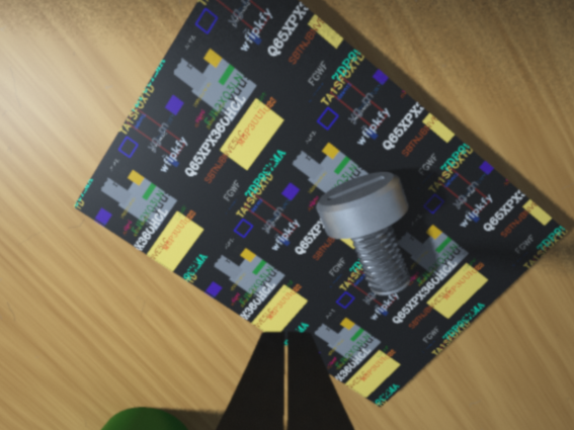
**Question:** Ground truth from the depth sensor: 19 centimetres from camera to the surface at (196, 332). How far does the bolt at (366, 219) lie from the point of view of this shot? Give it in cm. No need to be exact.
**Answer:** 13

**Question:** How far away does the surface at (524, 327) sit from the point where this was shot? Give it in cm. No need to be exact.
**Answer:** 19

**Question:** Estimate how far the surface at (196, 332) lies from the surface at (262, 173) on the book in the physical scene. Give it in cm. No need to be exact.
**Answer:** 9

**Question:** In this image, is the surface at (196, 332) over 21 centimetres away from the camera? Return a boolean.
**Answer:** False

